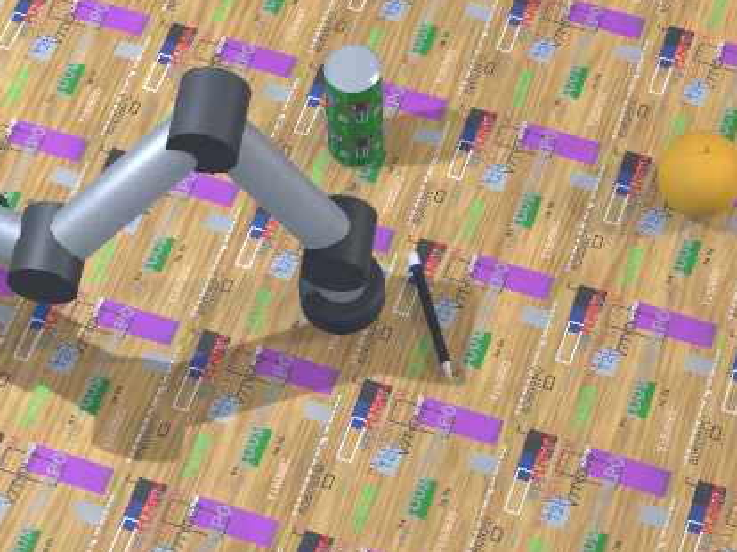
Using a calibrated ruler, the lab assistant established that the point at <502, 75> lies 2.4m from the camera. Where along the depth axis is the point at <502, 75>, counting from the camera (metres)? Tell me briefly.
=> 2.4m, going by the figure you gave.
